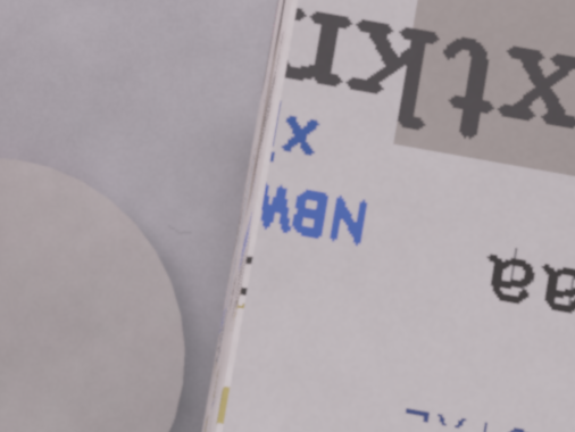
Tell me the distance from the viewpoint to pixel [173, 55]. 57.6 cm
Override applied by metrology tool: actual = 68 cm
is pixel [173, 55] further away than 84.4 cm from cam No
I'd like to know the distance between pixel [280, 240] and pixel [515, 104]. 4.5 cm
